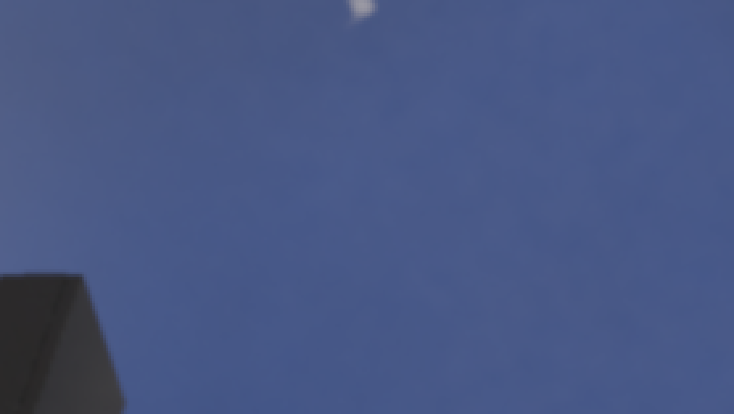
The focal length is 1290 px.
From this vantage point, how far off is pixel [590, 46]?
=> ~0.184 meters
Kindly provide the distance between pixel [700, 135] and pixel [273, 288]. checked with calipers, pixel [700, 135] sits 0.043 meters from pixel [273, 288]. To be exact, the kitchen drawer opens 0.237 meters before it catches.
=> 0.043 meters
